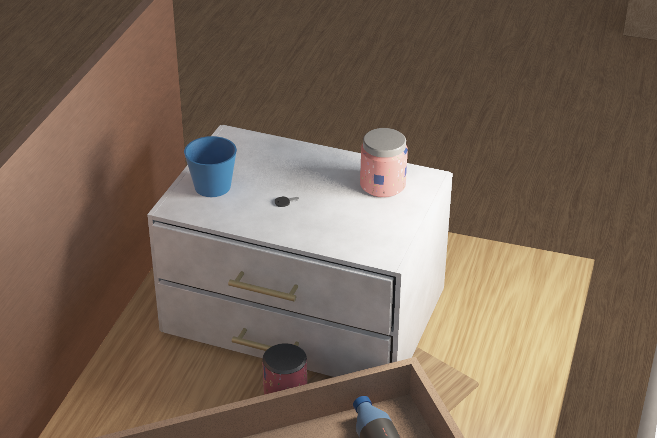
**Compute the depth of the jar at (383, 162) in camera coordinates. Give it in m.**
Approximately 2.15 meters.

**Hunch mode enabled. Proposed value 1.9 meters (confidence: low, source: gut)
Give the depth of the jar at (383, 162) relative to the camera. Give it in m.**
Approximately 2.15 meters.

